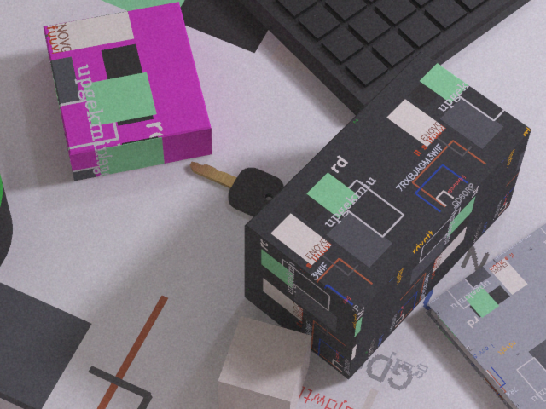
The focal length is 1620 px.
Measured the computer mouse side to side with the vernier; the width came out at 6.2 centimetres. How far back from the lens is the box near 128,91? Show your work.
Actual size ≈ 7.2 cm
Endpoints: (59, 104), (197, 76)
Apparent size = √((197 - 59)² + (104 - 76)²) = 141 px
Distance = focal length · actual size / apparent size = 1620 · 7.2 / 141 = 82.7 cm
